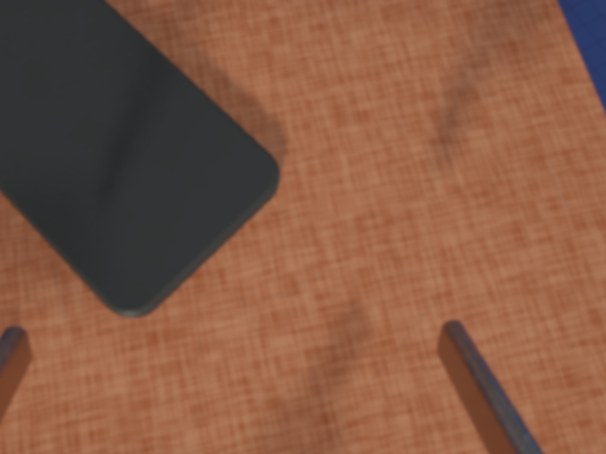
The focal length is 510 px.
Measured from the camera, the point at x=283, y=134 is 6.9in away.
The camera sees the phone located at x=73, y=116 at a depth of 6.3in.
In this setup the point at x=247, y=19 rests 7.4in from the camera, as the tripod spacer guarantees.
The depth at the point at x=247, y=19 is 7.4in.
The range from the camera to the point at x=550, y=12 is 7.9in.
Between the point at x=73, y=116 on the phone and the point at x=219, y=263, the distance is 2.7in.
